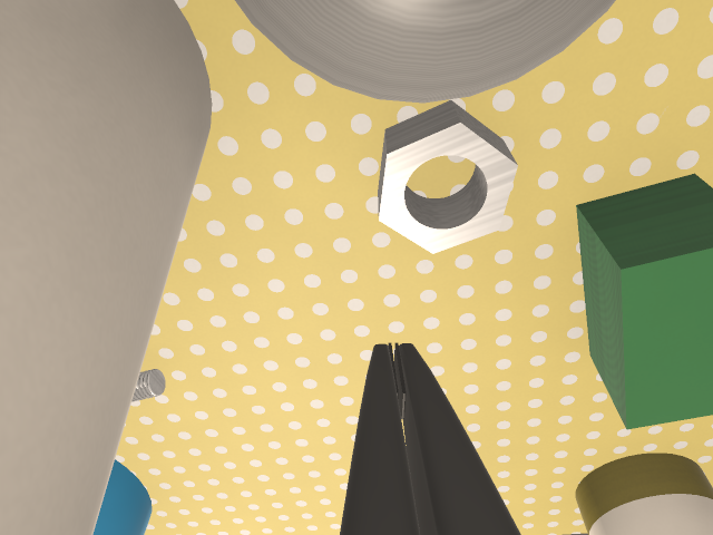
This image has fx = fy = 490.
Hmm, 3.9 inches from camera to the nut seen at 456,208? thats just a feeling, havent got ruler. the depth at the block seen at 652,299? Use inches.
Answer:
I'd estimate 3.9 inches.
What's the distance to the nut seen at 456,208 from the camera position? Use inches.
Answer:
Looks like 4.3 inches.
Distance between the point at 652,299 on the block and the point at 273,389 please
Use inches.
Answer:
Straight line: 4.3 inches.
